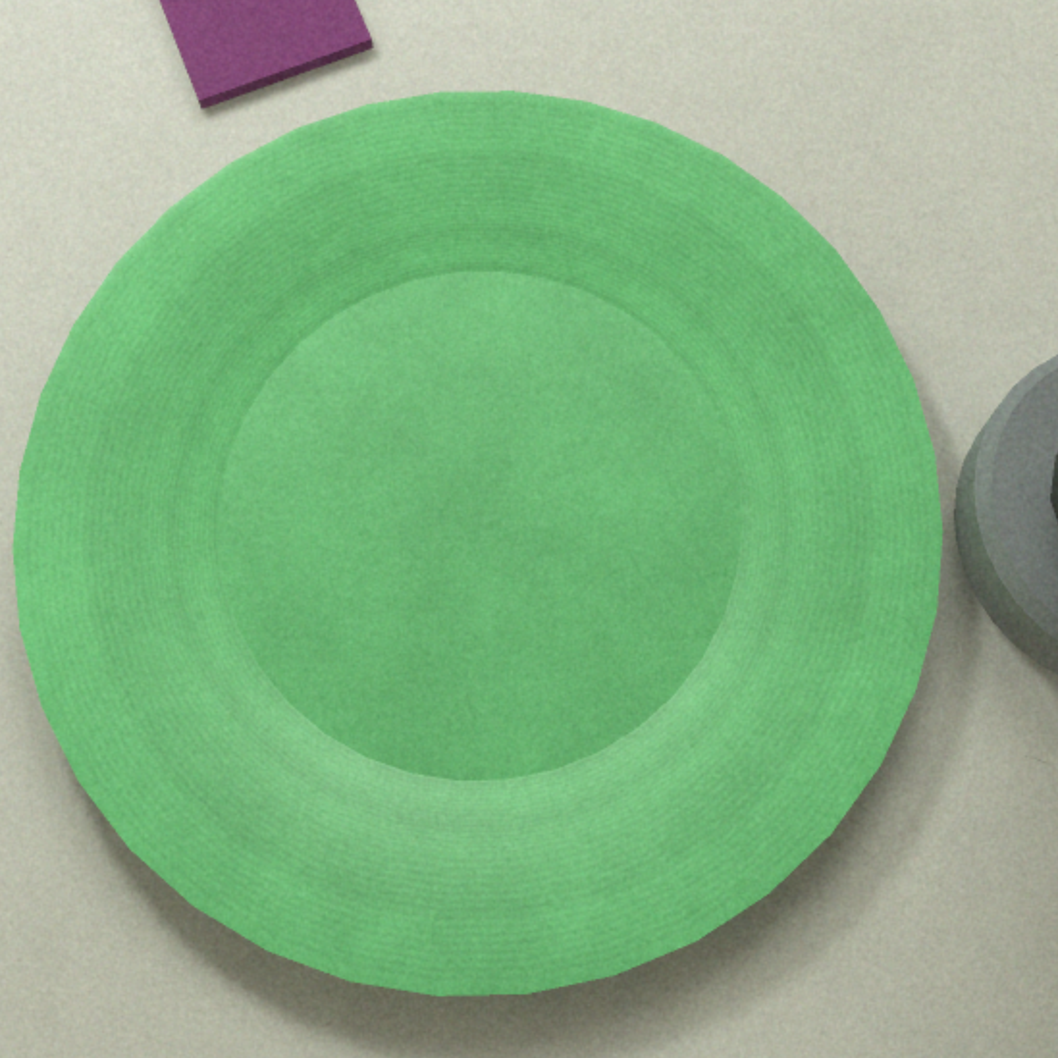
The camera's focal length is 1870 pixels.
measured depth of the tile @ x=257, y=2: 23.8 inches
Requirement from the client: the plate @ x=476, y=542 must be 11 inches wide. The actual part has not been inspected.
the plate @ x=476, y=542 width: 10.3 inches
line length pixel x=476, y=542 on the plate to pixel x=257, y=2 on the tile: 7.6 inches
